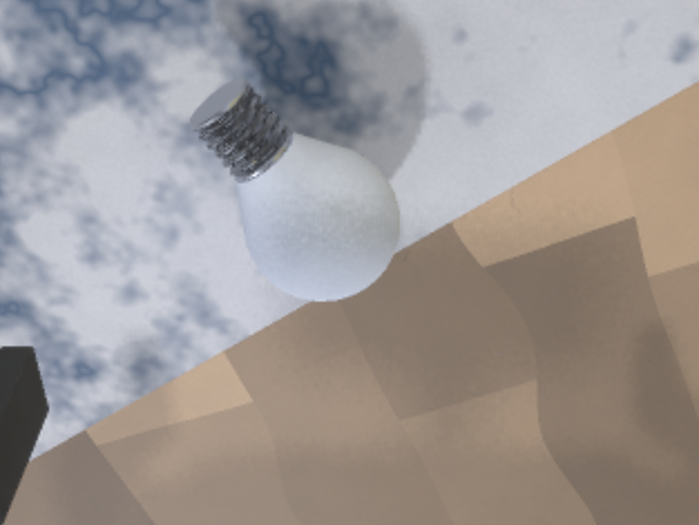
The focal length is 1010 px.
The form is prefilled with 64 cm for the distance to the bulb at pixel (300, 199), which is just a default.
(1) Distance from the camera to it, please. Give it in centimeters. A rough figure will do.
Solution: 18 cm
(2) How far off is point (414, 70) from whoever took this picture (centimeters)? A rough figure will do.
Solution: 20 cm
